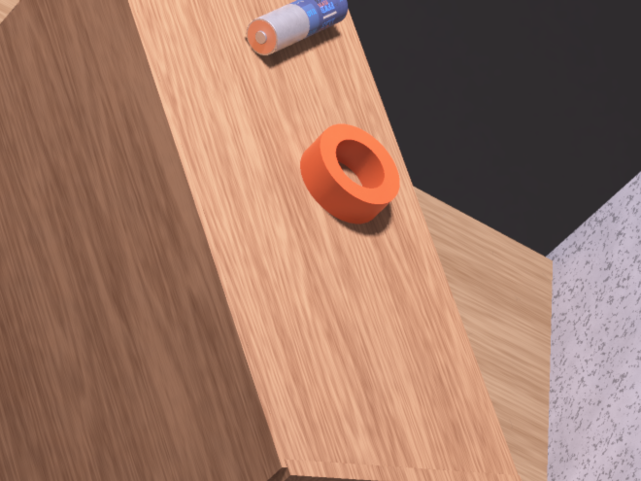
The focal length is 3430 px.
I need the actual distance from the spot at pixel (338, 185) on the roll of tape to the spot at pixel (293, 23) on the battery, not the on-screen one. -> 0.11 m.
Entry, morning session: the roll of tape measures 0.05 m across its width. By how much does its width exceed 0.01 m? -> 0.04 m.
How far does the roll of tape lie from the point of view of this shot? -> 1.78 m.
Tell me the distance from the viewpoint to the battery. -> 1.83 m.
